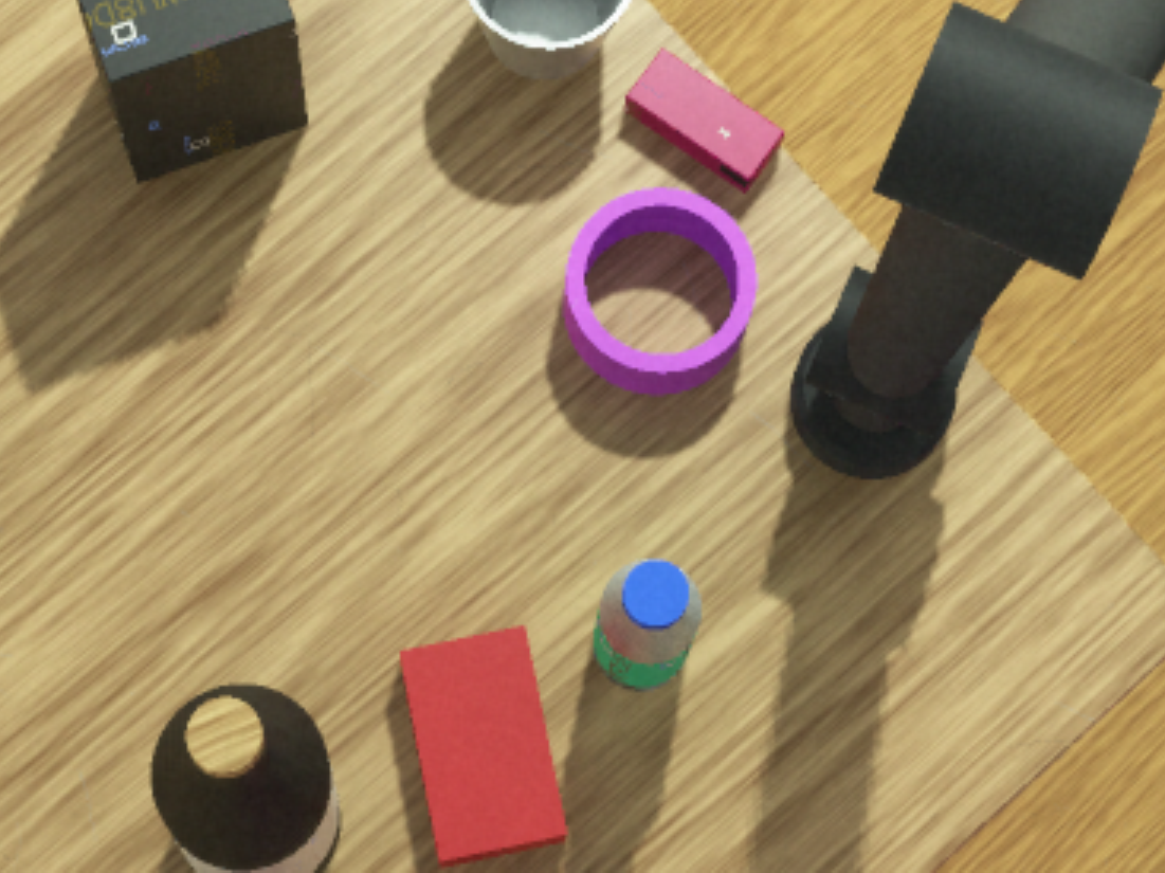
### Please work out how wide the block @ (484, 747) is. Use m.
roughly 0.06 m

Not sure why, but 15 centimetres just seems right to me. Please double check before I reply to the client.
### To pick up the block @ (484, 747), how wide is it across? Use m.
0.06 m

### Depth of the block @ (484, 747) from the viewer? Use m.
Maybe 1.71 m.

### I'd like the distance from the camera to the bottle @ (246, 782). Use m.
Roughly 1.47 m.

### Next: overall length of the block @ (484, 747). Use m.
Approximately 0.1 m.

